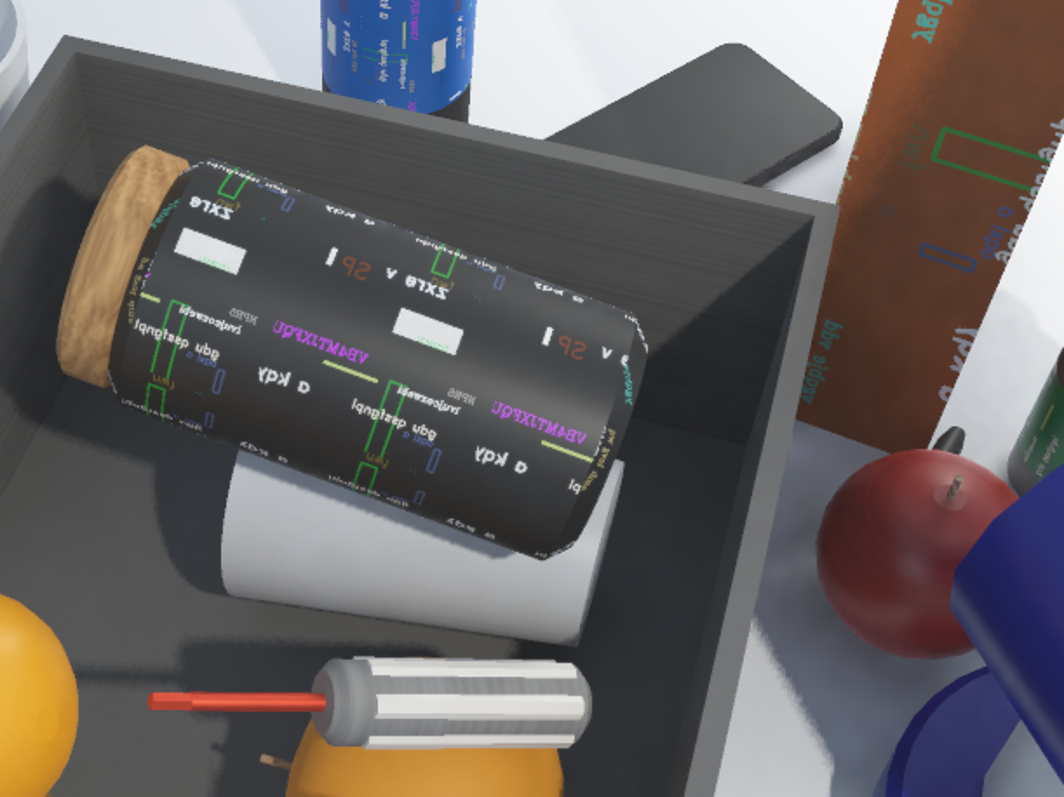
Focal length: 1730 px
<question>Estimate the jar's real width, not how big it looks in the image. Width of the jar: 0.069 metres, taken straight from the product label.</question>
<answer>0.069 metres</answer>
